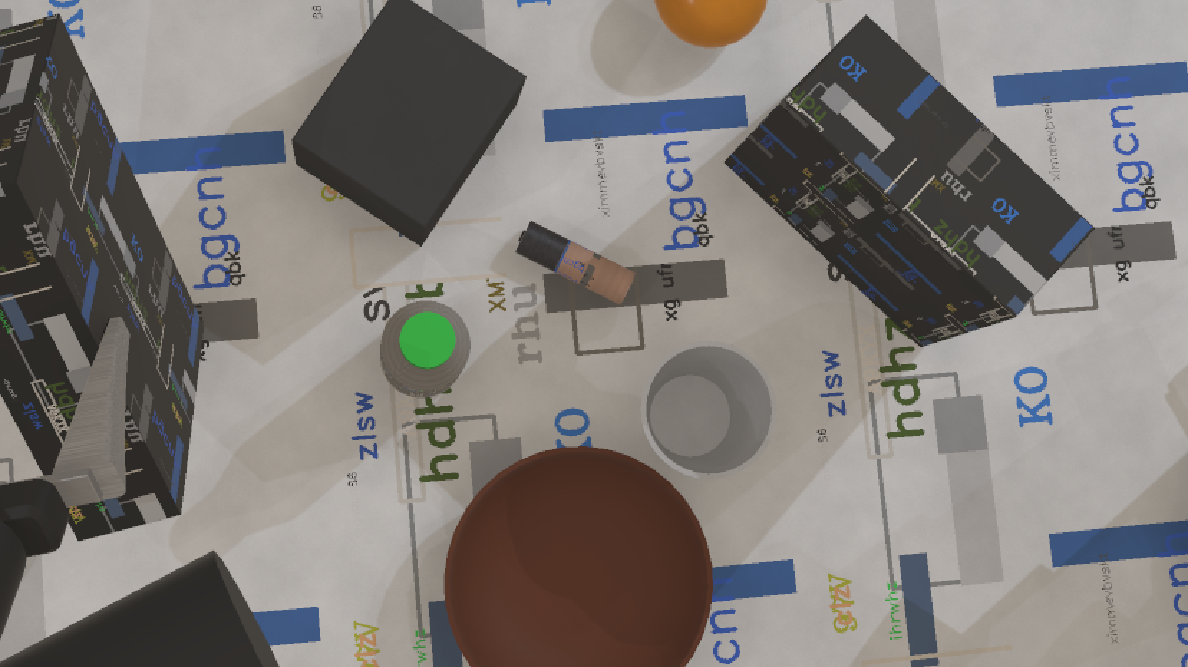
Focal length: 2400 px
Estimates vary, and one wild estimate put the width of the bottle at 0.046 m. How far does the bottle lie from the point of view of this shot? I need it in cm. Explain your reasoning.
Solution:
Actual span ~ 4.9 cm
Opposite edges: (380, 348), (469, 348)
Apparent span = 469 - 380 = 89 px
Depth = focal length * actual span / apparent span = 2400 * 4.9 / 89 = 132.1 cm
